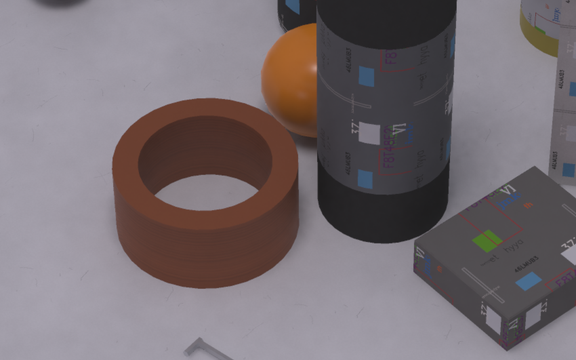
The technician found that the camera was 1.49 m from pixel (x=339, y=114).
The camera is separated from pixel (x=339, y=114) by 1.49 m.
